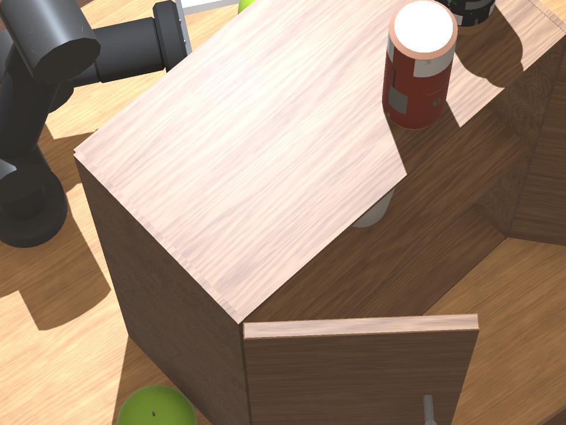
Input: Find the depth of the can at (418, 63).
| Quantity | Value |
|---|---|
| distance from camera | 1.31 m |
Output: 1.31 m
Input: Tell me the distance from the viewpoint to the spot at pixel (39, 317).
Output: 1.88 m
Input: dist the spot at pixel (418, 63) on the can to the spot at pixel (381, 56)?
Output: 0.14 m
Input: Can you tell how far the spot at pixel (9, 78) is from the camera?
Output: 1.65 m
